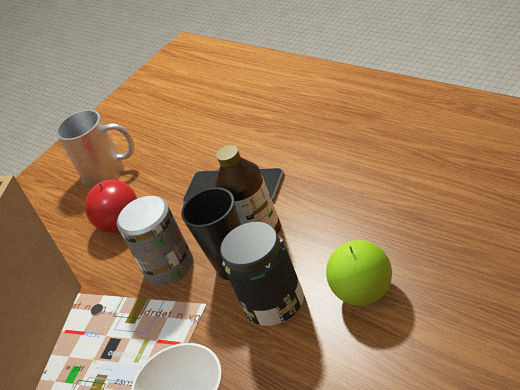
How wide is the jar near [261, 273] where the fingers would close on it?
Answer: 78 millimetres
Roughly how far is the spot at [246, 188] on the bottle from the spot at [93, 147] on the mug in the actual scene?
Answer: 340 millimetres
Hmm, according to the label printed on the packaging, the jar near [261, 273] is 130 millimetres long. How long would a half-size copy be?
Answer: 65 millimetres
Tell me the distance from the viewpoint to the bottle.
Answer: 1200 millimetres
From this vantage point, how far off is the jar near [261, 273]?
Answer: 1082 millimetres
